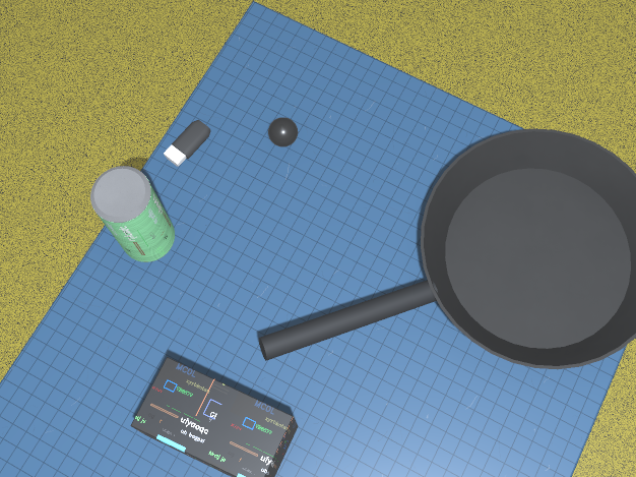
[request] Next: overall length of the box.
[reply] 0.13 m or so.
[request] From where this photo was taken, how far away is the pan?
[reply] Roughly 1.003 m from the viewpoint.
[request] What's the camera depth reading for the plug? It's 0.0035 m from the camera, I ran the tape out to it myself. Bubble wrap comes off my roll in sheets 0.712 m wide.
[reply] It looks closer to 1.034 m, so I'd double-check that 0.0035 m.
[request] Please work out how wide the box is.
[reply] It's about 0.066 m across.
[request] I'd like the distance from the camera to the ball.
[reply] About 1.024 m.
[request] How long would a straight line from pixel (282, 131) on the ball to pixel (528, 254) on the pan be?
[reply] roughly 0.277 m
